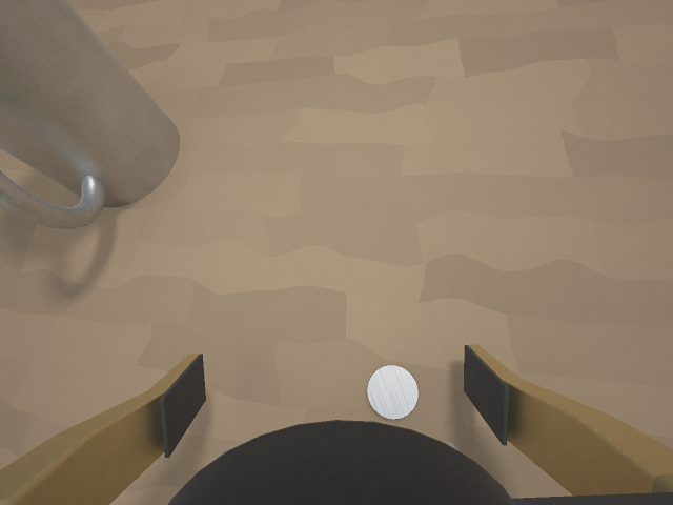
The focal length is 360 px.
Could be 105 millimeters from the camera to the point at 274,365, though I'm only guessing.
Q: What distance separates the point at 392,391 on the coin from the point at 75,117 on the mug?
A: ~177 millimeters.
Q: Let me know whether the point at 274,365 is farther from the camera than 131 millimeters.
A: Yes.
